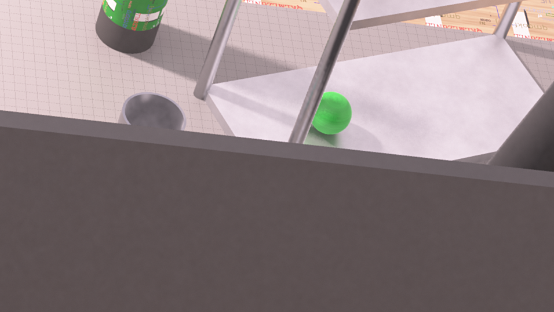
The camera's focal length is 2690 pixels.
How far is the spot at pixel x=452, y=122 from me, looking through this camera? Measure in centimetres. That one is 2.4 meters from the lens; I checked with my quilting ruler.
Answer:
240
